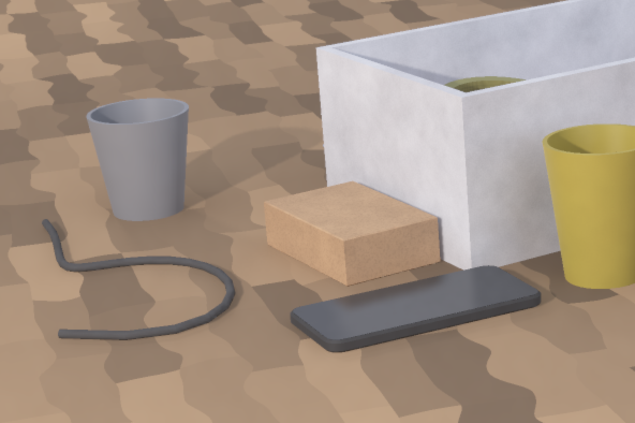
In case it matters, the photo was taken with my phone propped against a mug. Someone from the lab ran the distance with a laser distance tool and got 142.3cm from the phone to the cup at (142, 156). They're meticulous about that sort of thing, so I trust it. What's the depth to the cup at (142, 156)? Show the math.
Distance from the camera = 142.3 cm (as stated)
No estimate is needed, so the answer is 142.3 cm.
